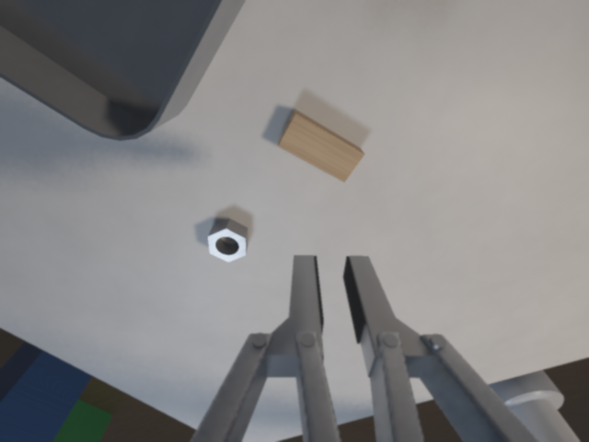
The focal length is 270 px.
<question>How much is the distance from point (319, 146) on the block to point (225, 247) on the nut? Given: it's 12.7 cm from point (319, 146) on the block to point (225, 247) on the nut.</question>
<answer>12.7 cm</answer>
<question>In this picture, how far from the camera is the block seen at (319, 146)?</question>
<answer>19.3 cm</answer>
